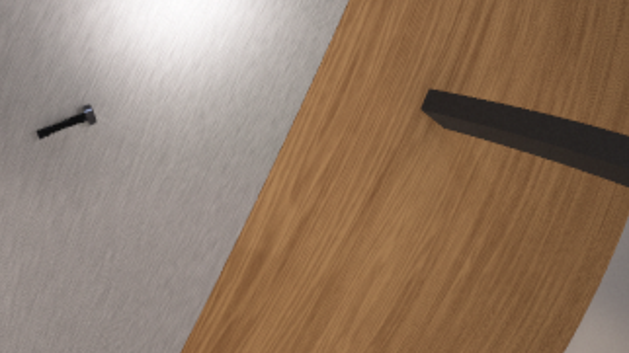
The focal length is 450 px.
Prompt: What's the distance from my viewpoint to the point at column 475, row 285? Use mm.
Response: 2209

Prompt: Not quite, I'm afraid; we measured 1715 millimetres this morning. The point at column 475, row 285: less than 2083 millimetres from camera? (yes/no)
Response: Yes.

